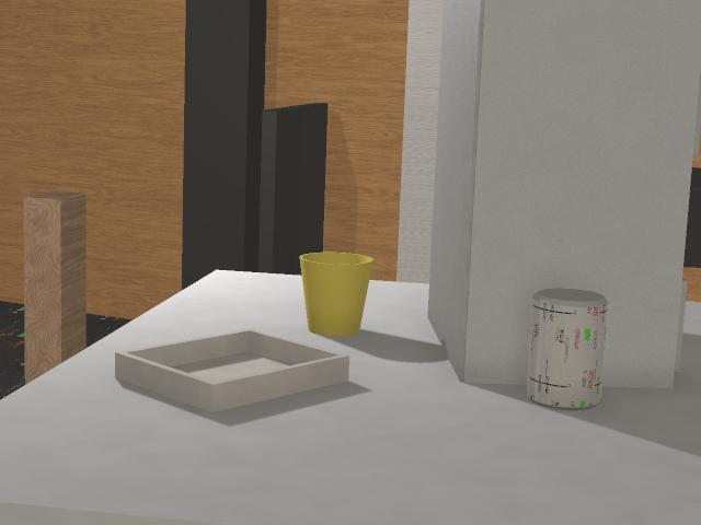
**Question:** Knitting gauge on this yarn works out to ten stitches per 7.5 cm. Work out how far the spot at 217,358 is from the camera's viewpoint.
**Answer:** About 130.5 cm.

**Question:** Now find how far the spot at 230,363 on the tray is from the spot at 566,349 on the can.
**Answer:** About 36.6 cm.

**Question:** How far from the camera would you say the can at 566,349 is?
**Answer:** About 115.2 cm.

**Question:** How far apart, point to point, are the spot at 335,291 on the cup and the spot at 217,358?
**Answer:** About 19.1 cm.

